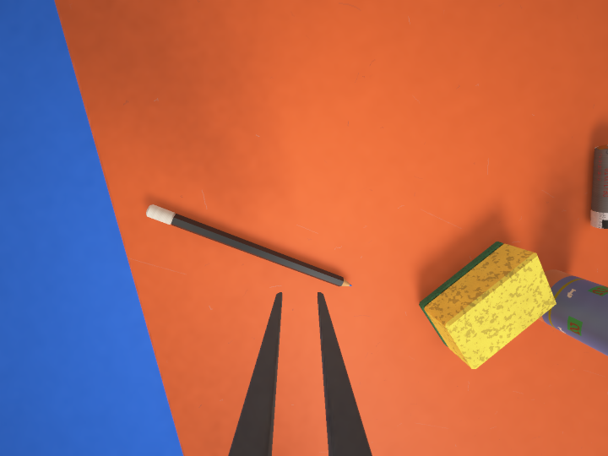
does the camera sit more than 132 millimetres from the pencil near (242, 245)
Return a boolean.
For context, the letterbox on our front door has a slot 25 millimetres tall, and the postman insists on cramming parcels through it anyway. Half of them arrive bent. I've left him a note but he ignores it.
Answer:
True
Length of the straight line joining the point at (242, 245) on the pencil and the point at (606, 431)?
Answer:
528 millimetres
